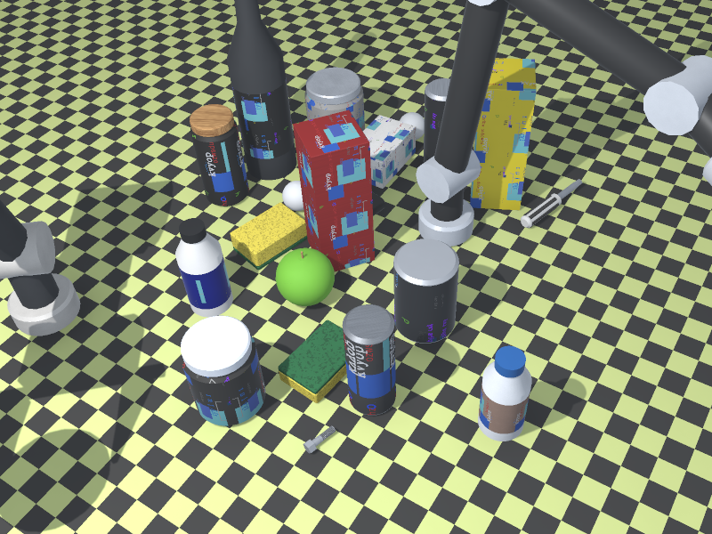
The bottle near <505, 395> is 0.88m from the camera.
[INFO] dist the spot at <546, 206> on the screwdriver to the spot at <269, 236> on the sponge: 0.429m
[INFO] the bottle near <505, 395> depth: 0.88m
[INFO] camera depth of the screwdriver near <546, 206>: 1.203m
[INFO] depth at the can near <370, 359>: 0.891m
